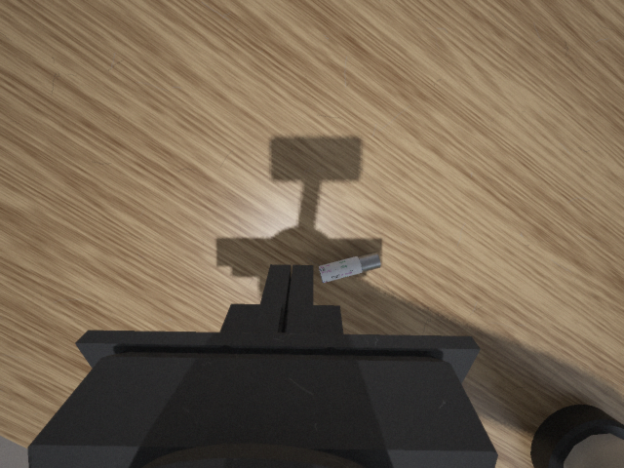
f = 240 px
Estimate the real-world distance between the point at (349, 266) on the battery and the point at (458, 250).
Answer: approx 101 mm
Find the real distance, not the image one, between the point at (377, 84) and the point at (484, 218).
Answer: Somewhere around 146 mm.
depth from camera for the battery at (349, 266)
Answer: About 197 mm from the camera.
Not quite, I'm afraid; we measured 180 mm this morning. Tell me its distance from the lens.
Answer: Using the given value, 180 mm.
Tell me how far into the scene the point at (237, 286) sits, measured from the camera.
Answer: Depth: 191 mm.
